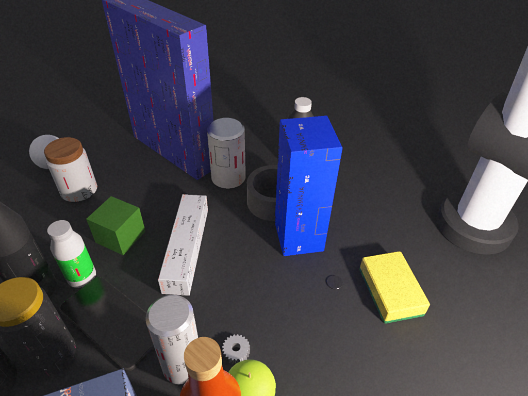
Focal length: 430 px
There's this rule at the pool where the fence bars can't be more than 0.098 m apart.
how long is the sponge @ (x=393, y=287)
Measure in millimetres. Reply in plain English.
The longest visible dimension of the sponge @ (x=393, y=287) is 103 mm.

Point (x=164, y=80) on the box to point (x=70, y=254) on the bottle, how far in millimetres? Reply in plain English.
Straight-line distance, point (x=164, y=80) on the box to point (x=70, y=254) on the bottle: 322 mm.

